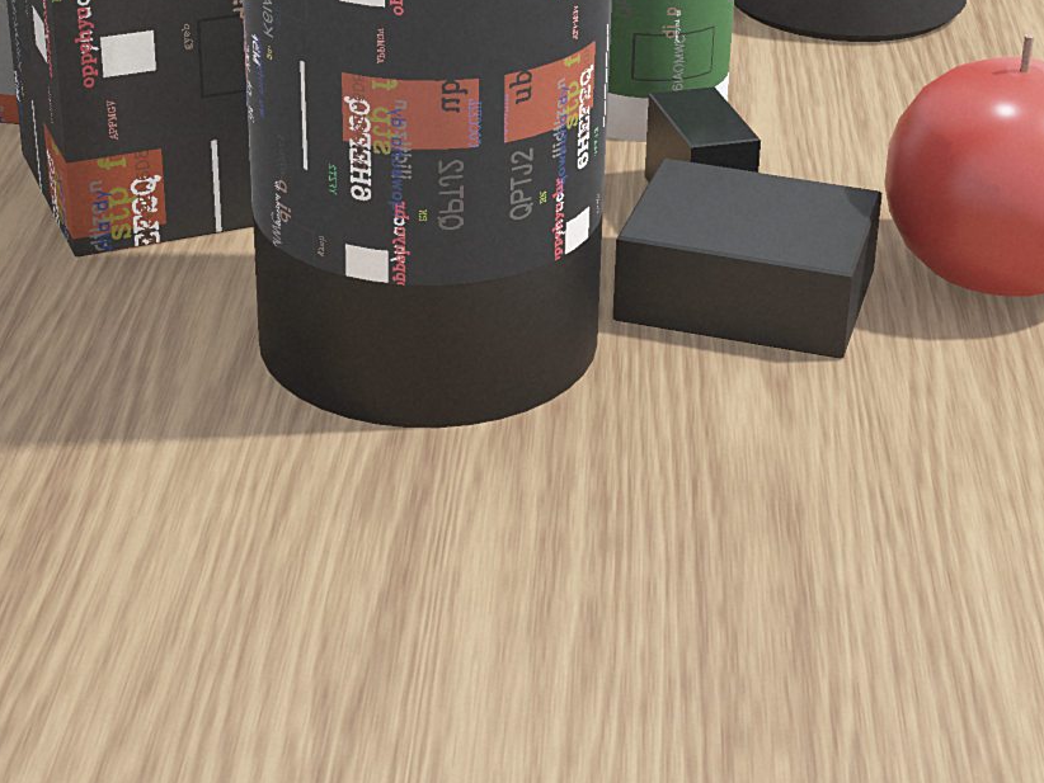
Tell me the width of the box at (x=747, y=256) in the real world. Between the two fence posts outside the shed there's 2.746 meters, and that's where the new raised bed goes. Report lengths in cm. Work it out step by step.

Distance from the camera ≈ 56.9 cm
Edges: (618, 234), (870, 276)
Apparent span = √((870 - 618)² + (276 - 234)²) = 255 px
Focal length ≈ 2170 px
Real span = distance from the camera · apparent span / focal length = 56.9 · 255 / 2170 = 6.7 cm
